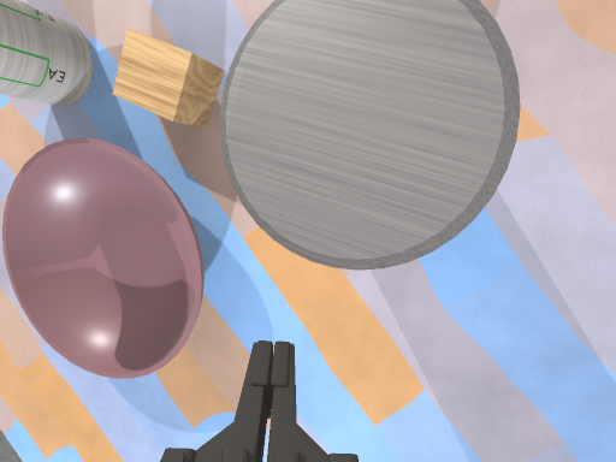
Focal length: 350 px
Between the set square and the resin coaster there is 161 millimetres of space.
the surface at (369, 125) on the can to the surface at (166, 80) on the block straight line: 142 millimetres.
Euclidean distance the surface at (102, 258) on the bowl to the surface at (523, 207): 268 millimetres.
